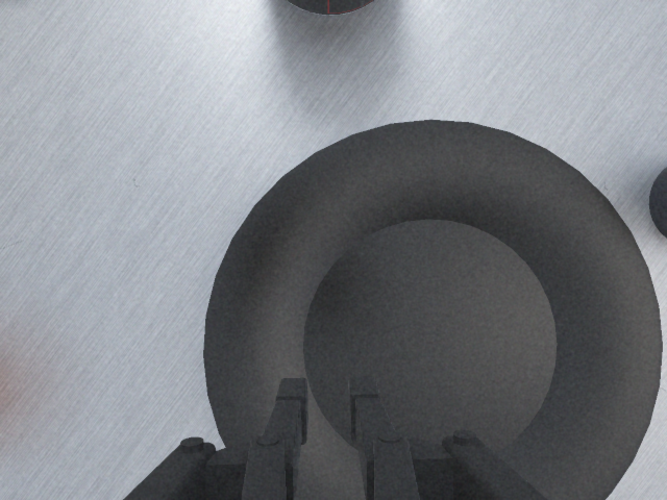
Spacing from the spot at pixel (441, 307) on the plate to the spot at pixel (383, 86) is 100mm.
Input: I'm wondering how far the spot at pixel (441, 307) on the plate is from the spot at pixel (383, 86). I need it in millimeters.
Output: 100mm
